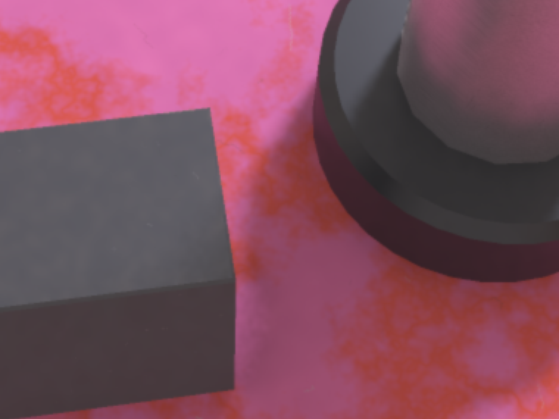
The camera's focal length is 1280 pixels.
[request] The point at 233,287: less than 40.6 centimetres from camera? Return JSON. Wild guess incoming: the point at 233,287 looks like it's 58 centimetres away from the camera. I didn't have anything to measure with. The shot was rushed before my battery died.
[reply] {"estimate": true}
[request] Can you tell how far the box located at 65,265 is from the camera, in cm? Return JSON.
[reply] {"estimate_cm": 27.2}
